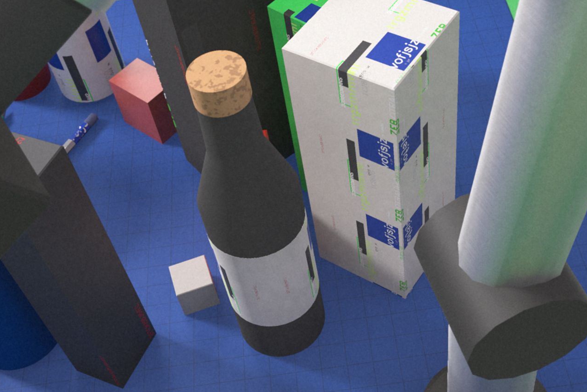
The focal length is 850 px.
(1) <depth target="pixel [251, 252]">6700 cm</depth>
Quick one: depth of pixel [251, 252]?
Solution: It looks closer to 47.9 cm, so I'd double-check that 6700 cm.
